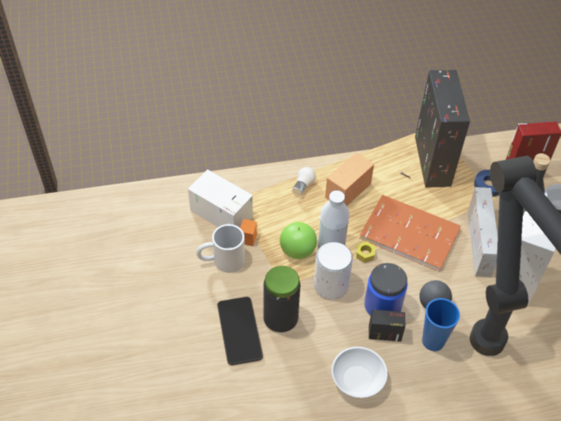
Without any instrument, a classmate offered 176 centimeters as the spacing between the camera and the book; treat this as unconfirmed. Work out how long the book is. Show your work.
Depth ≈ 176.8 cm
Edges: (370, 215), (450, 248)
Span in pixels = √((450 - 370)² + (248 - 215)²) = 87 px
Focal length ≈ 800 px
True span = depth × span in pixels / focal length = 176.8 × 87 / 800 = 19.2 cm
